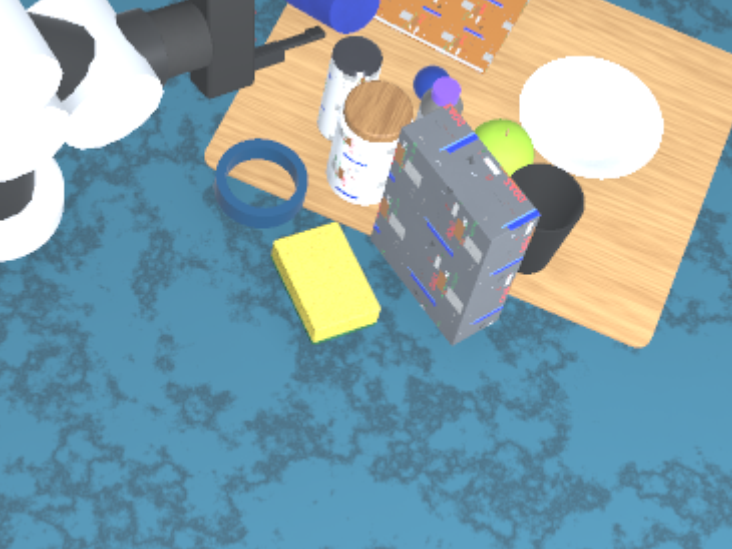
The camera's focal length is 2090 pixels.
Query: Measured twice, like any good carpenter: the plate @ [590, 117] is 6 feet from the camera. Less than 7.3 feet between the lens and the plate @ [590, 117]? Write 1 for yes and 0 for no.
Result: 1
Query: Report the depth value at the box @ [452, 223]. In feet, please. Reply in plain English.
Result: That's 5.2 feet.
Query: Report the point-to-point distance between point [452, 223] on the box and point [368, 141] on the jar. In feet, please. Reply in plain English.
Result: I get 0.4 feet.
